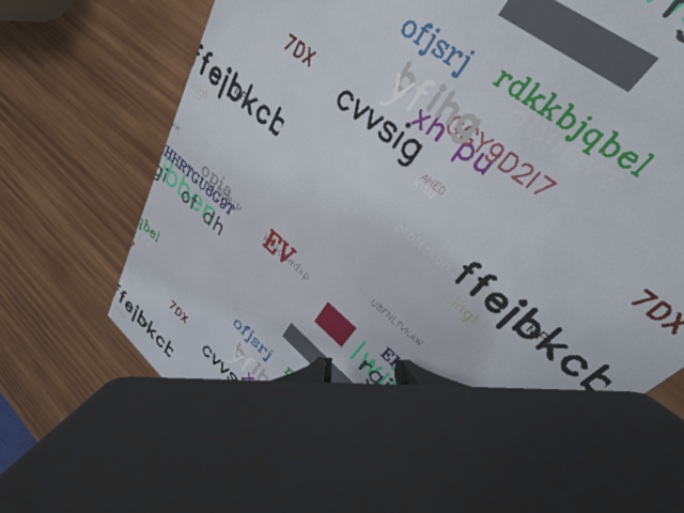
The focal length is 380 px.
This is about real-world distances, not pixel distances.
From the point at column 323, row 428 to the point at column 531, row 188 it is 95 millimeters.
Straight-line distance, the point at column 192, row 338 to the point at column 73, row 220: 115 millimeters.
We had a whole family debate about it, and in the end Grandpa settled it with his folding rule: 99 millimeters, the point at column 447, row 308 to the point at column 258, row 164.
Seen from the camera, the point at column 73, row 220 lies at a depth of 240 millimeters.
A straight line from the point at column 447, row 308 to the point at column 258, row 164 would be 99 millimeters long.
